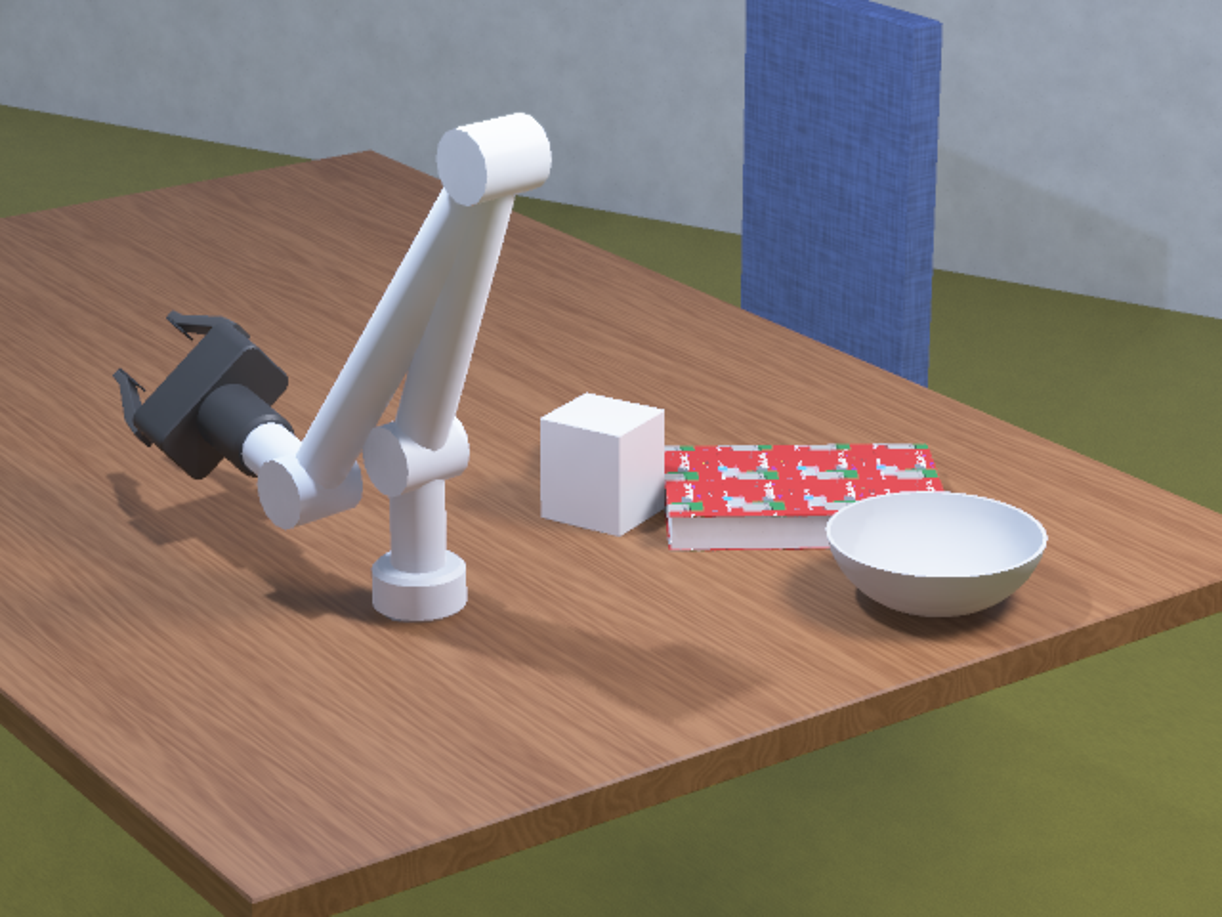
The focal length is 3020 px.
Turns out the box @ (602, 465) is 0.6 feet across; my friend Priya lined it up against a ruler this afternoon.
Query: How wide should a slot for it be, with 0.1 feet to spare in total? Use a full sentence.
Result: That comes to 0.7 feet.
